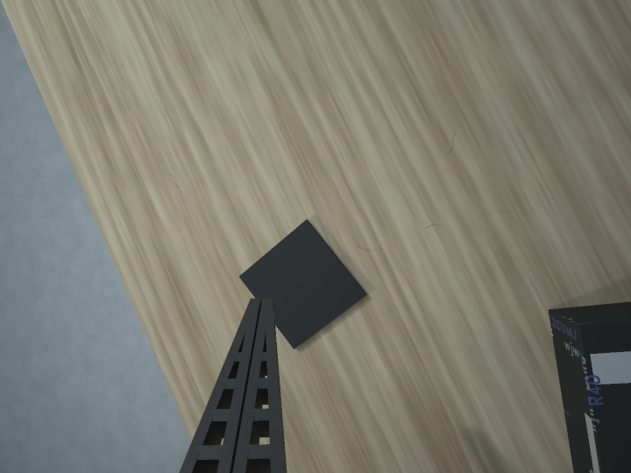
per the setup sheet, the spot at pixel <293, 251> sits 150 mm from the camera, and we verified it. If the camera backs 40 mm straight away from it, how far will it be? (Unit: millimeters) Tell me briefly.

It works out to 190 mm.

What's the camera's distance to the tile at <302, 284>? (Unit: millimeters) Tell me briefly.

The distance from the camera to the tile at <302, 284> is 150 mm.

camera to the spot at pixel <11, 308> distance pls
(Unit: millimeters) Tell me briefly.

The distance from the camera to the spot at pixel <11, 308> is 831 mm.

